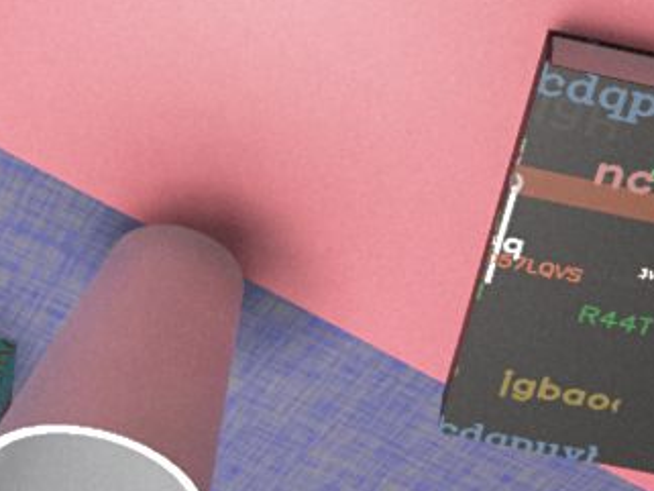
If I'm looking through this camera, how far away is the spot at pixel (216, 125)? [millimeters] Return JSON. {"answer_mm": 482}
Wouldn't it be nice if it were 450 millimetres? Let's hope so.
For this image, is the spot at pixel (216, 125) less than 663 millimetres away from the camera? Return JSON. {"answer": true}
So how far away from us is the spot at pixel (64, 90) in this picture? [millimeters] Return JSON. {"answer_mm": 483}
